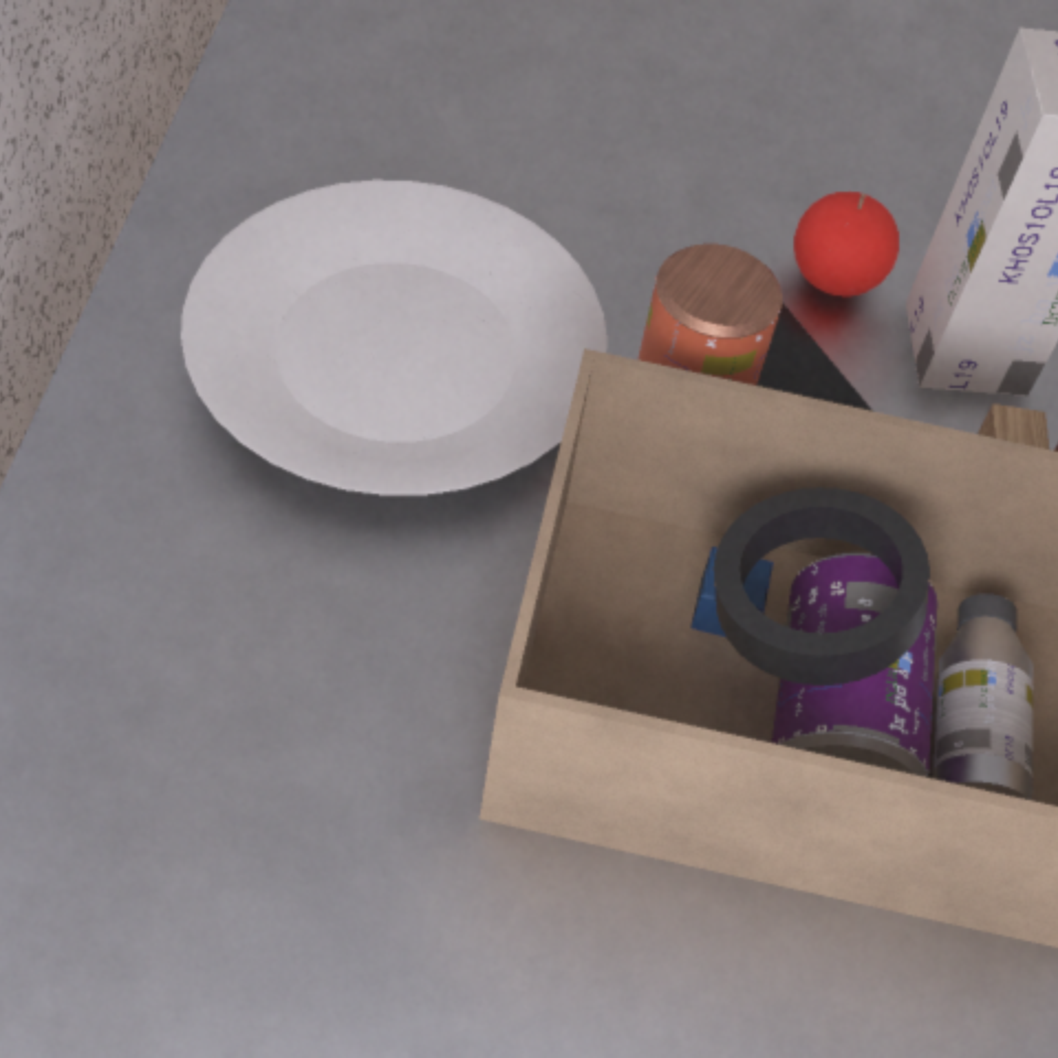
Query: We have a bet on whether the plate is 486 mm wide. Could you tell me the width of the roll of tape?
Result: Close to 98 mm.
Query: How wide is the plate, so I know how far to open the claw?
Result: My estimate is 239 mm.
